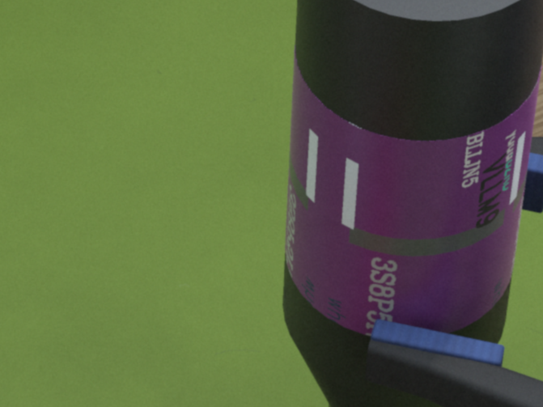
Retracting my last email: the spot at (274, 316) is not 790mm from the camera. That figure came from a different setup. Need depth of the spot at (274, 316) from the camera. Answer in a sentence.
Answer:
That's 930mm.
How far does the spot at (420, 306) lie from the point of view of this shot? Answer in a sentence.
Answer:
It's about 733mm away.
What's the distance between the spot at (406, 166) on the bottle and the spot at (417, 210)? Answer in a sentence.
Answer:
My estimate is 16mm.
